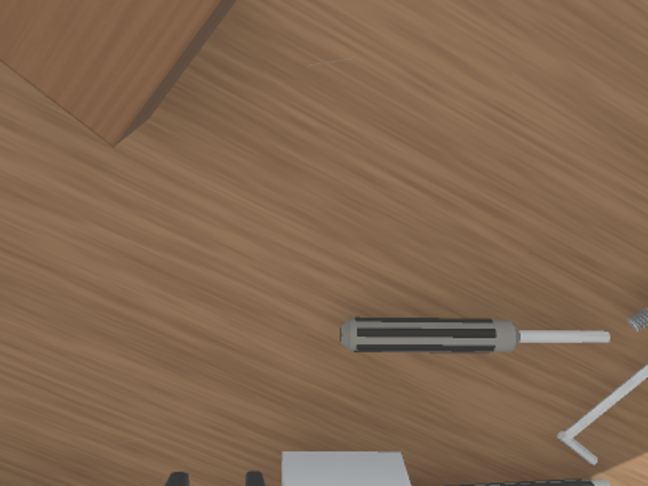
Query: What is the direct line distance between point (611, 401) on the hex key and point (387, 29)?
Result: It's about 16.4 cm.
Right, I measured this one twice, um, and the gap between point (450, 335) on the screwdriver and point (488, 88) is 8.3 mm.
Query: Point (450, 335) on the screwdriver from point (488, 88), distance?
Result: That 8.3 mm doesn't fit this picture. I'd estimate 8.3 cm.
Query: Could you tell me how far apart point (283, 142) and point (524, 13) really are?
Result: Around 8.2 cm.
